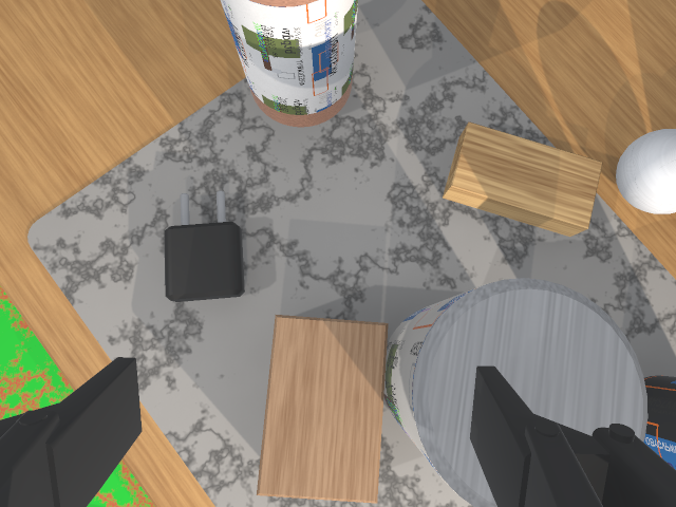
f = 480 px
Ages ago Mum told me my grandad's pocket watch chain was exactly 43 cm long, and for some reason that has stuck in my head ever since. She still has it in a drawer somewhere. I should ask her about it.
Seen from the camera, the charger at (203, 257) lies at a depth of 24 cm.
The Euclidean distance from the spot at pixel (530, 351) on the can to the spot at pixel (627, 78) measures 23 cm.
